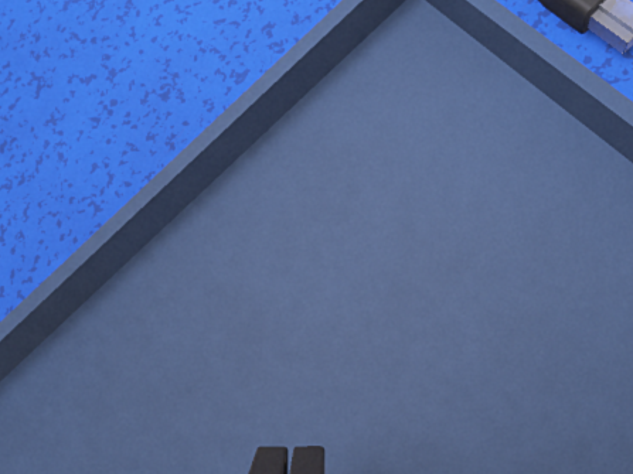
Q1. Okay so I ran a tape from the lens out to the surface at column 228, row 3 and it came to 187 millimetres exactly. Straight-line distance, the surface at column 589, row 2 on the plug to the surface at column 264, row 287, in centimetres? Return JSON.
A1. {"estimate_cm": 11.2}

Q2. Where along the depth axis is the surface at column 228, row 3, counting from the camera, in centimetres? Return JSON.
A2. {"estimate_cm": 18.7}

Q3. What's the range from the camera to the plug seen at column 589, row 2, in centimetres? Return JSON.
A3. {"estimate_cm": 14.3}

